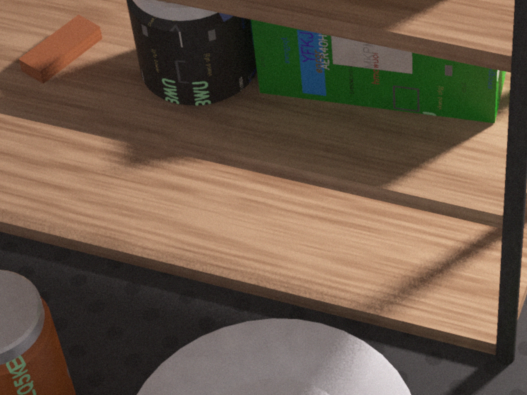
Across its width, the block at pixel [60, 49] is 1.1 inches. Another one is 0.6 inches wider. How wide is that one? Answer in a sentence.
It works out to 1.7 inches.
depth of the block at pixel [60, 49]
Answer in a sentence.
The depth is 47.3 inches.
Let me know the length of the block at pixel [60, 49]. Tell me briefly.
2.7 inches end to end.
